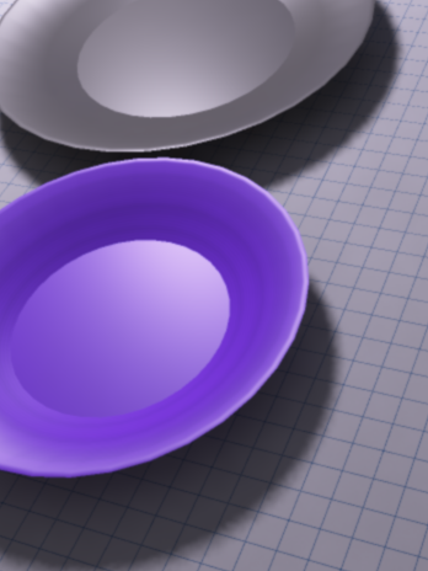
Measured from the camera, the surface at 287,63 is 57.5 cm away.
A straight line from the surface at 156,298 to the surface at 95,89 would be 17.7 cm long.
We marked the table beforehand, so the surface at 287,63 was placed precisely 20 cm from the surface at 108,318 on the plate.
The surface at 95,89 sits 60.5 cm from the camera.
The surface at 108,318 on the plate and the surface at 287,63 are 20 cm apart.
